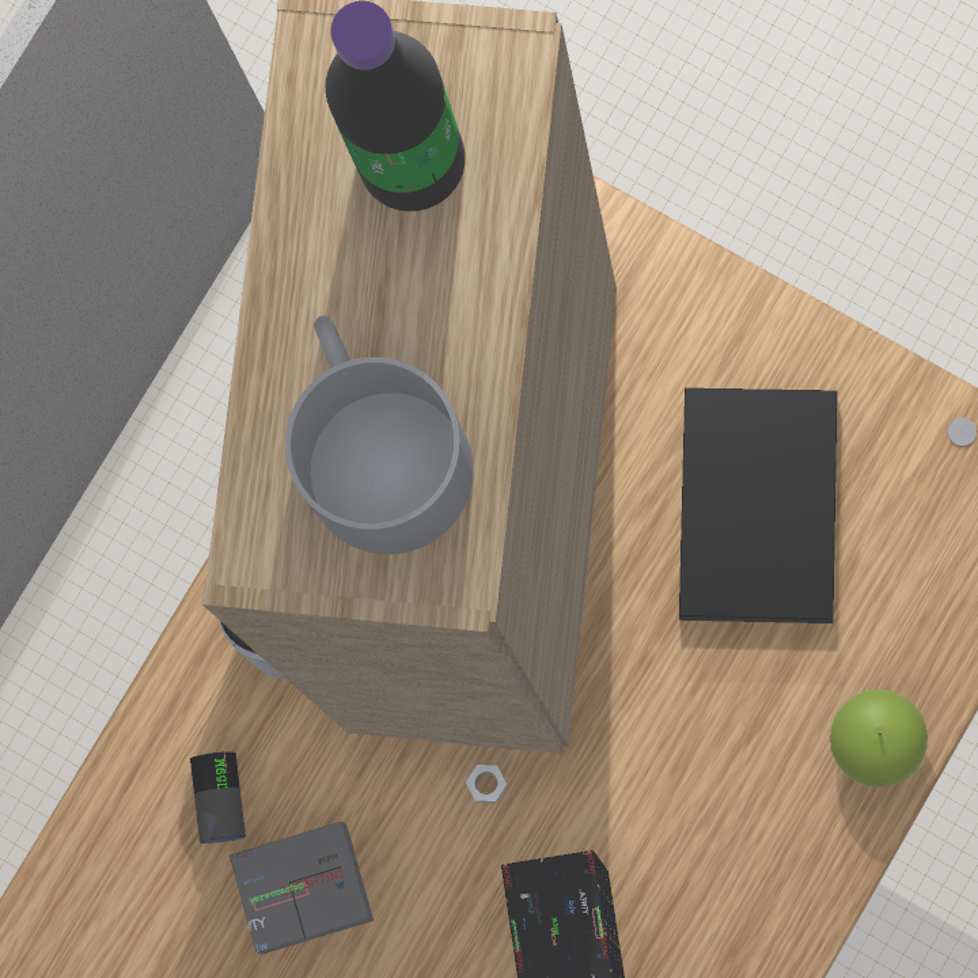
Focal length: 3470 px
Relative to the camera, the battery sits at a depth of 2.47m.
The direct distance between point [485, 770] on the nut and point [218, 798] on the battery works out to 0.19m.
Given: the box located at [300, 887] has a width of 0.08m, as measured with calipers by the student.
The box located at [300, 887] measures 0.08m across.
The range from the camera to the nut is 2.32m.
